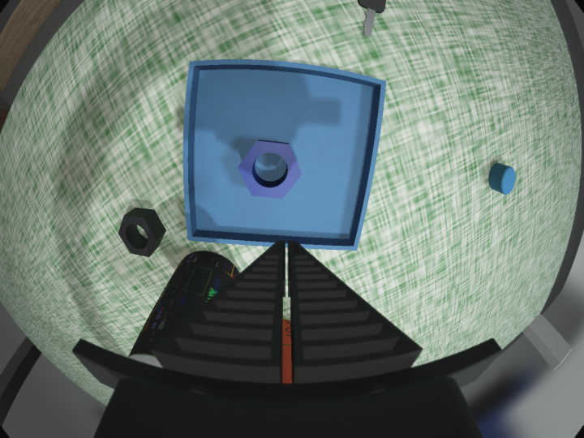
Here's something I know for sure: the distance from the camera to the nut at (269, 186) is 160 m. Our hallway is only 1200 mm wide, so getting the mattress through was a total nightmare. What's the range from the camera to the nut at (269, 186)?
160 m can't be right. It looks like about 156 mm.
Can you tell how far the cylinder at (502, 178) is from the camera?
163 mm
